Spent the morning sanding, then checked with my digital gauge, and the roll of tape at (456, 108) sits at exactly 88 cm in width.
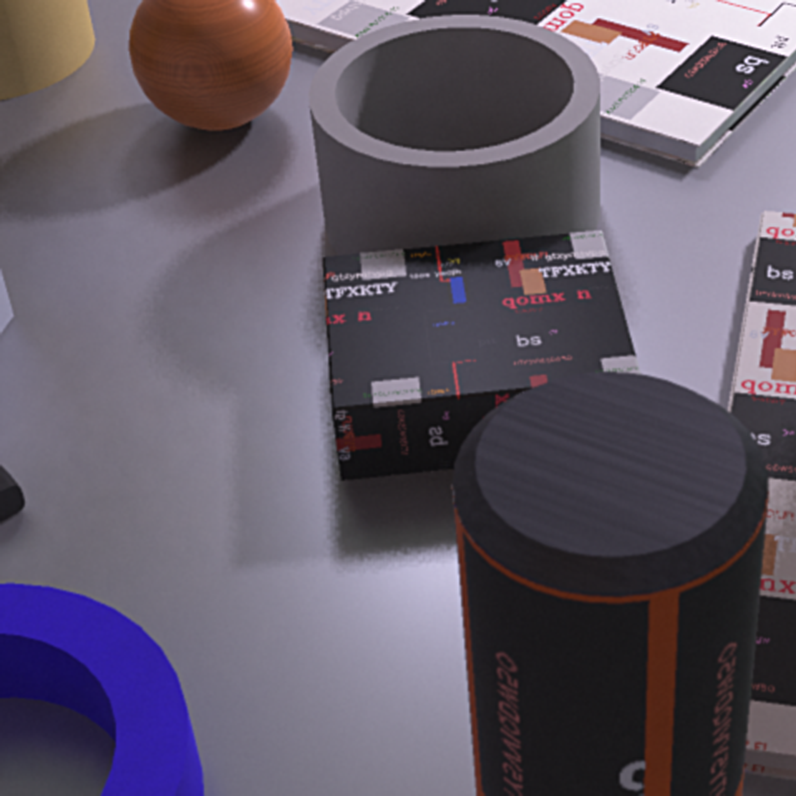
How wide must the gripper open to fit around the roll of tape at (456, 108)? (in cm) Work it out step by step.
88 cm can't be right, so I'll go by the picture.
Distance ≈ 53.2 cm
Edge pixels: (316, 142), (598, 115)
Apparent span = √((598 - 316)² + (142 - 115)²) = 283 px
Focal length ≈ 1720 px
Physical span = distance × apparent span / focal length = 53.2 × 283 / 1720 = 8.8 cm
